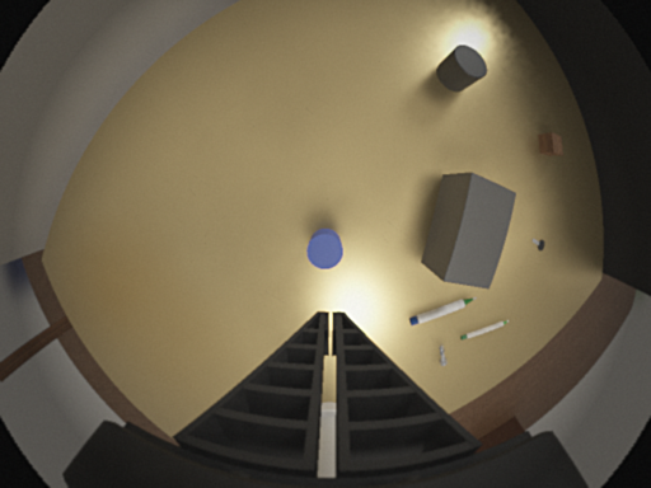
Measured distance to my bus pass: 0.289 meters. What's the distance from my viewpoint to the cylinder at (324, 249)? 0.245 meters
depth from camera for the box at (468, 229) 0.206 meters
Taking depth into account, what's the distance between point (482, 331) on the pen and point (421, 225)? 0.227 meters
